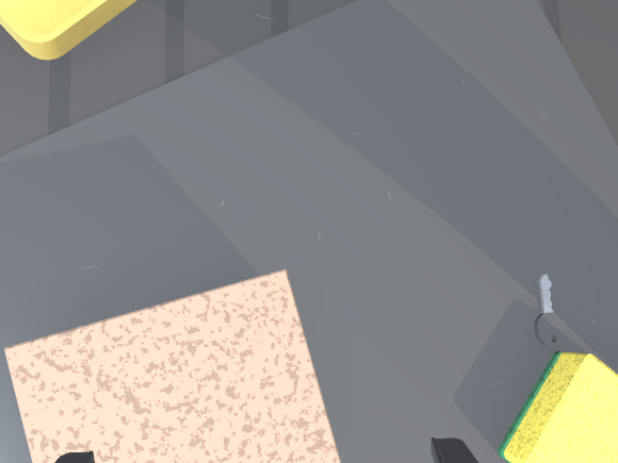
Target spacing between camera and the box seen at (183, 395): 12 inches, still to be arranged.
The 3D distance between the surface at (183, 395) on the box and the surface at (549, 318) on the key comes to 9 inches.
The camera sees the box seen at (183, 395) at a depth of 10 inches.
